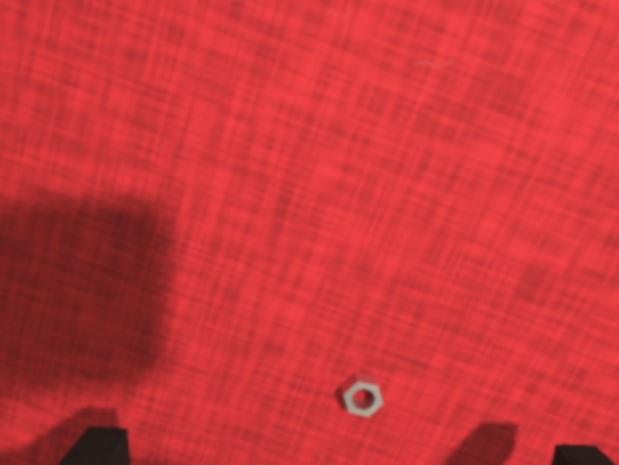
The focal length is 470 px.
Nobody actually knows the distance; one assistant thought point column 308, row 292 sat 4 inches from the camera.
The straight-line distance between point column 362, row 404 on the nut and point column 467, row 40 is 4 inches.
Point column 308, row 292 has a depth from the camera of 5 inches.
